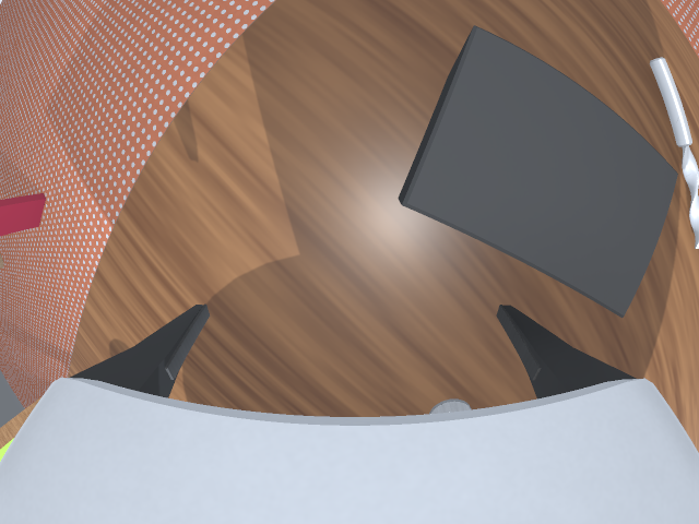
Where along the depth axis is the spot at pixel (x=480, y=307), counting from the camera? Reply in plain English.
It's roughly 9.8 centimeters from the lens.
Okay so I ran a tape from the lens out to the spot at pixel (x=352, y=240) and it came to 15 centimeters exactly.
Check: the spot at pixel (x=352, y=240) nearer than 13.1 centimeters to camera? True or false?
false
